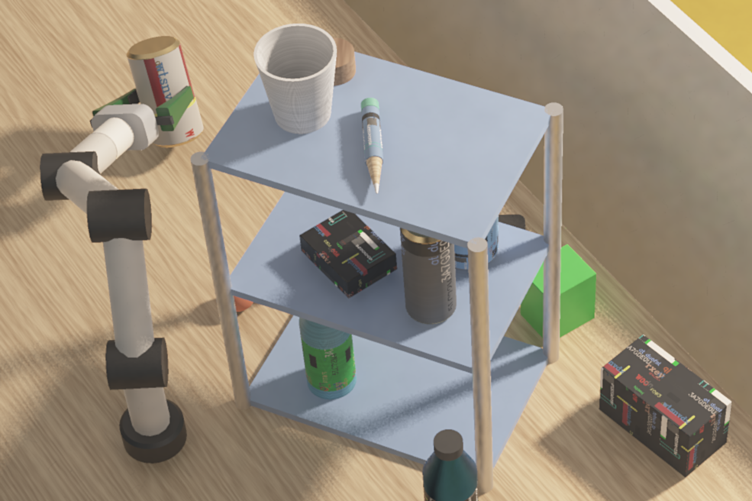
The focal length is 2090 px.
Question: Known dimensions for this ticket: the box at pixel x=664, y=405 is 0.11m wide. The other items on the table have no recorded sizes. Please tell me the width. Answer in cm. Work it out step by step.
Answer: Physical span = 11.0 cm, as given
There's nothing to calculate: the width is 11.0 cm.
